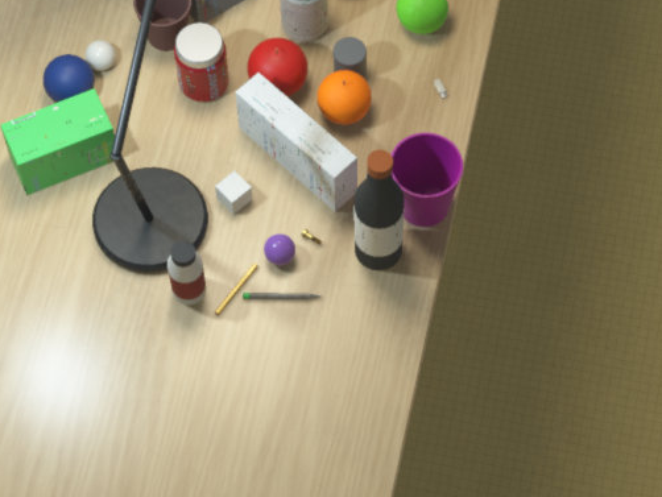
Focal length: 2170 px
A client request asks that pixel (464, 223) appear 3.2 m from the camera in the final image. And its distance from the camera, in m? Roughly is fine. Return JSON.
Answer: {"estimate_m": 3.6}
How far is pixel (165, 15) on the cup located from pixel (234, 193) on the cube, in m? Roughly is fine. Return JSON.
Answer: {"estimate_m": 0.3}
